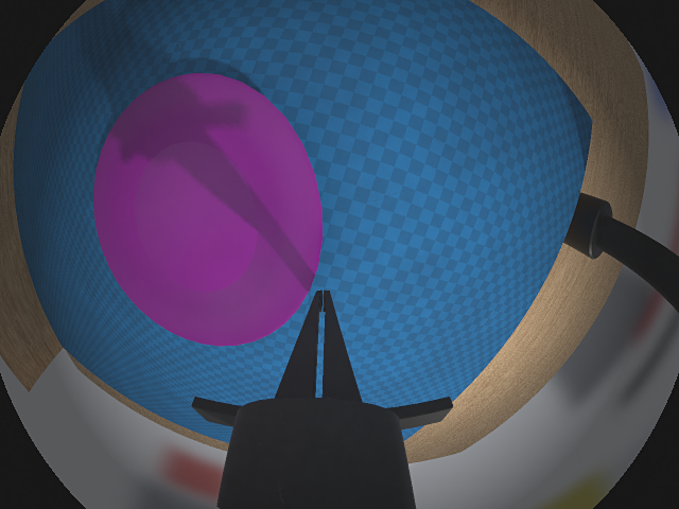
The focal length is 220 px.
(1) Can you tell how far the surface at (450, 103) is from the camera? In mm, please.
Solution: 128
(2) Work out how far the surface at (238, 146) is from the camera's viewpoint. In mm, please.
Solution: 129
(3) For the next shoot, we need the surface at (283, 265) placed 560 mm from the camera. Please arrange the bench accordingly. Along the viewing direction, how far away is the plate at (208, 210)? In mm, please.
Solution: 149
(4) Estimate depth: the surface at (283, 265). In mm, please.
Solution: 159
